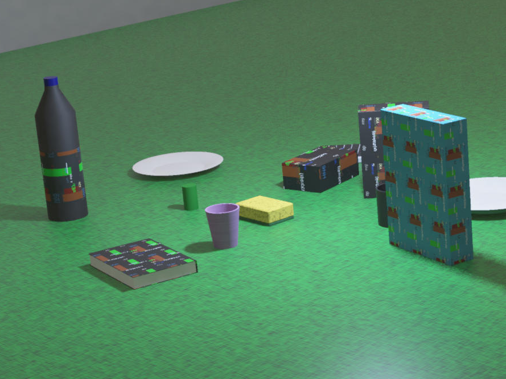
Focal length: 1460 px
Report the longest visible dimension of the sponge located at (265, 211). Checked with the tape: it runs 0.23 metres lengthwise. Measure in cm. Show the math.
True span = 23.0 cm (from the question)
Answer: 23.0 cm
